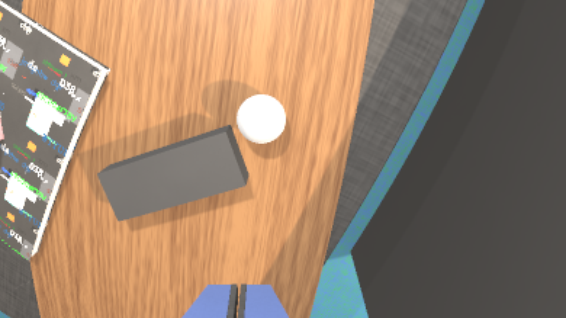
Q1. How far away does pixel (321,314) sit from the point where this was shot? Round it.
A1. 130 centimetres

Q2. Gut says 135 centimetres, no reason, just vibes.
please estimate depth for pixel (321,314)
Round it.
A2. 130 centimetres

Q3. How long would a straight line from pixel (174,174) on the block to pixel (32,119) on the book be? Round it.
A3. 15 centimetres

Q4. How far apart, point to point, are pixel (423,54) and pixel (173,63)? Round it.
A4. 22 centimetres

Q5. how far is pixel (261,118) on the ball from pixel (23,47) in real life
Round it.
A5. 24 centimetres

